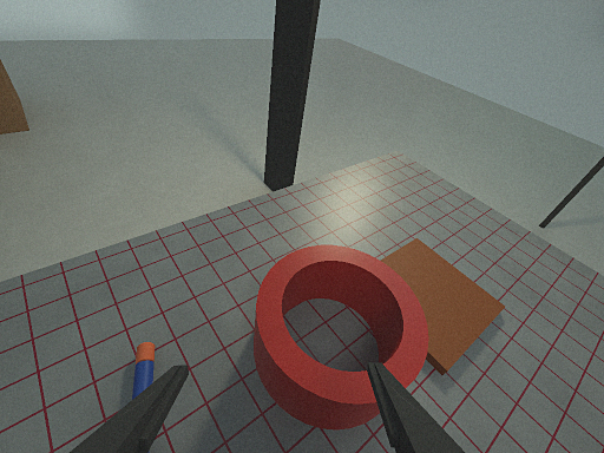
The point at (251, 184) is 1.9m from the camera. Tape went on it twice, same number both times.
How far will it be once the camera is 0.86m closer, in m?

1.04m

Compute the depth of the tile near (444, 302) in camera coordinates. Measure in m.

0.255m

